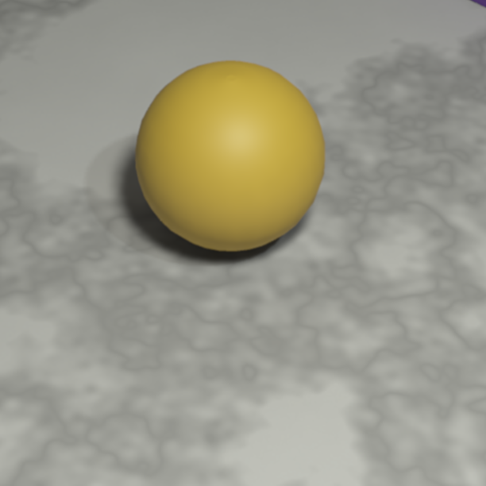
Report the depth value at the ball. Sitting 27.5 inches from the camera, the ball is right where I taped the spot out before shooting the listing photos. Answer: 27.5 inches
